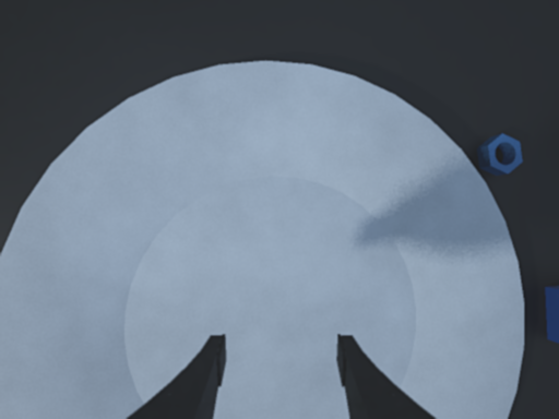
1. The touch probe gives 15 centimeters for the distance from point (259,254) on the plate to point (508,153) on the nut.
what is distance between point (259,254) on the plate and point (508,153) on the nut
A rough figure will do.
15 centimeters
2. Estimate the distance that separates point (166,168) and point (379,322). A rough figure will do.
13 centimeters
